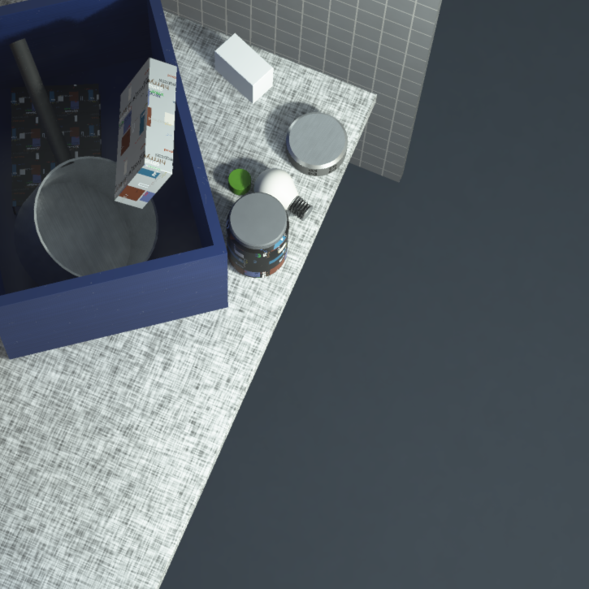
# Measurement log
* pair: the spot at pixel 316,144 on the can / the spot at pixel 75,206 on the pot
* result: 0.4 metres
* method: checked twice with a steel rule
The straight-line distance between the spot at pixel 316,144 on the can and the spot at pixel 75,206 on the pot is 0.4 metres.
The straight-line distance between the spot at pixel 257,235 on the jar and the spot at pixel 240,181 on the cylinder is 0.2 metres.
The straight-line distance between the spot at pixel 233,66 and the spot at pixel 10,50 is 0.4 metres.
